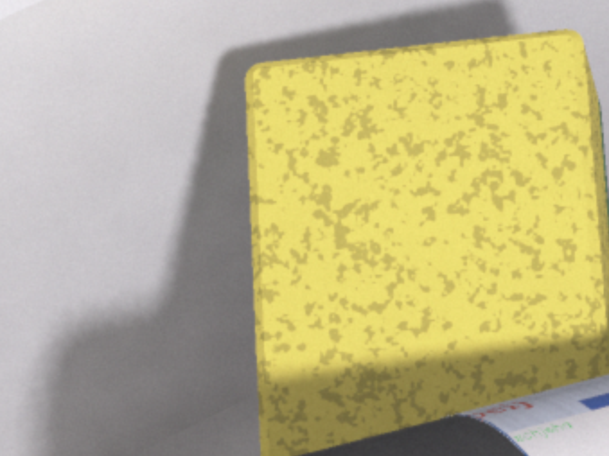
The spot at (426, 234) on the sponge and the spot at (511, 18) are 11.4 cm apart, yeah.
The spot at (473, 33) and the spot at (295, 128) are 9.7 cm apart.
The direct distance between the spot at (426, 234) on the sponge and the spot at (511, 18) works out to 11.4 cm.
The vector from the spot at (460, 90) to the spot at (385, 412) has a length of 6.7 cm.
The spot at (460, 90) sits 56.9 cm from the camera.
